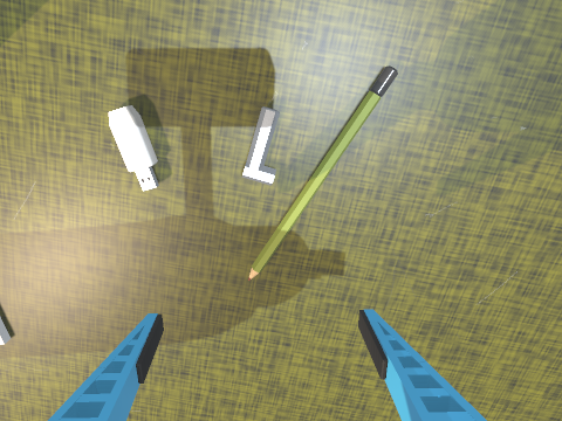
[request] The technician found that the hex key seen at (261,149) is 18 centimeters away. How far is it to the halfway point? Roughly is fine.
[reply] 9 centimeters.
